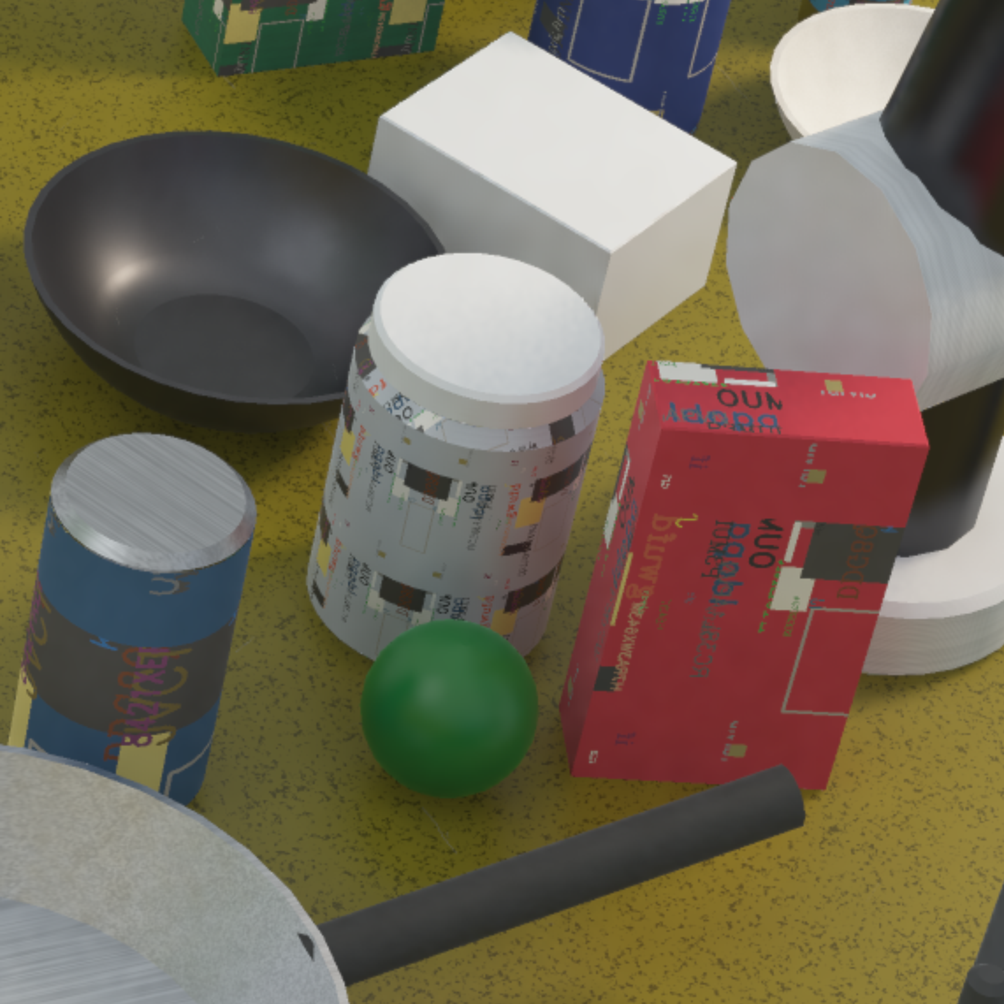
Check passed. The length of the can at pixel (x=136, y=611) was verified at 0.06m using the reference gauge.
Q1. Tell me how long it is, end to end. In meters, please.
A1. 0.06m

